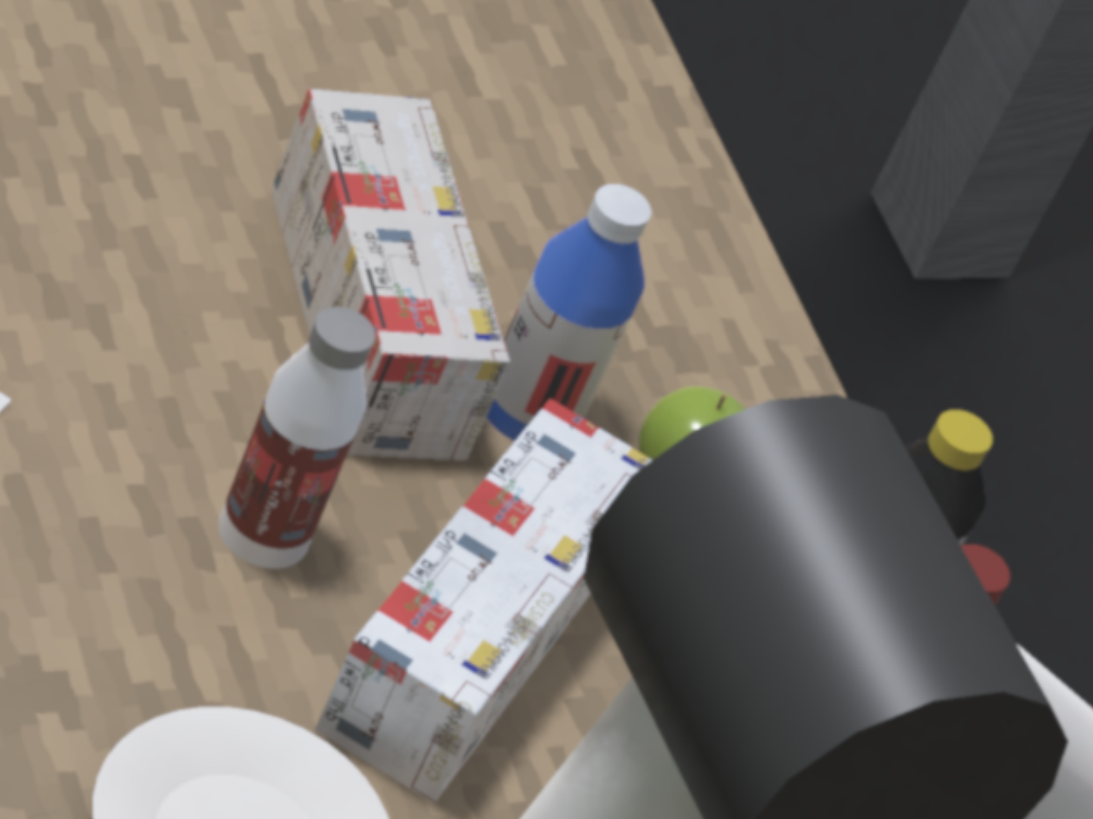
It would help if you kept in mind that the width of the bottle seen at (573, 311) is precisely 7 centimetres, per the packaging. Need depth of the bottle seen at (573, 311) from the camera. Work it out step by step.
Real size = 7.0 cm, as given
Endpoints: (524, 292), (621, 336)
Apparent size = sqrt((621 - 524)^2 + (336 - 292)^2) = 107 px
Focal length: about 4080 px
Distance from the camera = focal length * real size / apparent size = 4080 * 7.0 / 107 = 266.9 cm
